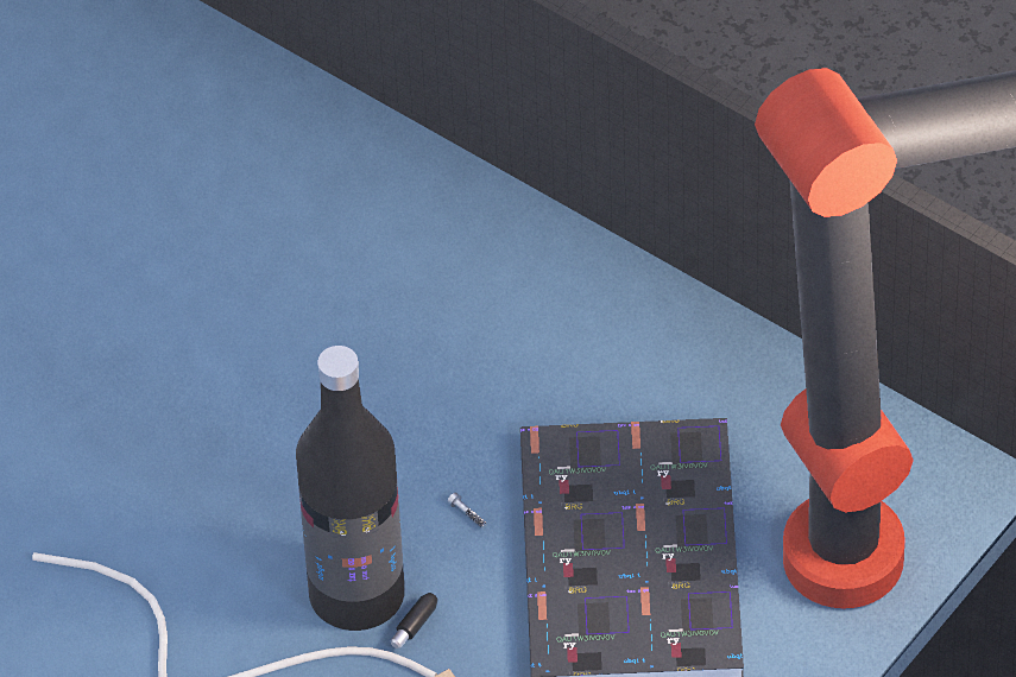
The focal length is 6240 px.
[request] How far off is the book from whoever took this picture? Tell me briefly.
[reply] I'd estimate 4.93 m.
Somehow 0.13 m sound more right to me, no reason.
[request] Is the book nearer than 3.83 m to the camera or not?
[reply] Nope.
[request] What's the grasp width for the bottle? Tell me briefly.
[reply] Close to 0.07 m.
